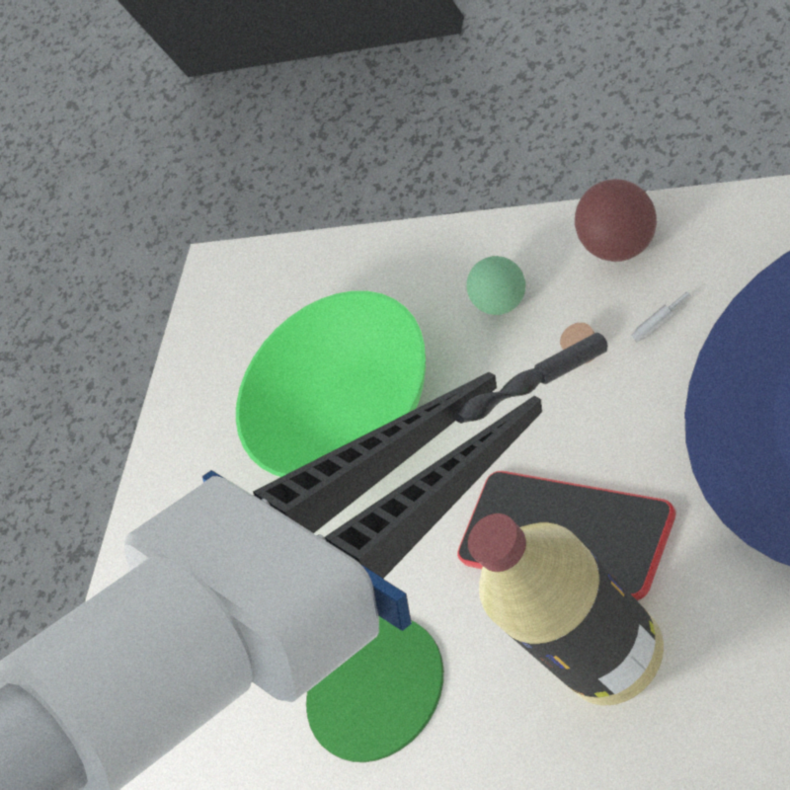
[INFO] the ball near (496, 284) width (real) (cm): 4
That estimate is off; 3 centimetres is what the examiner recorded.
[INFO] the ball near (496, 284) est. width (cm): 3
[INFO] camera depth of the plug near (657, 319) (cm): 92
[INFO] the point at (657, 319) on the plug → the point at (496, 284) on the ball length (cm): 9
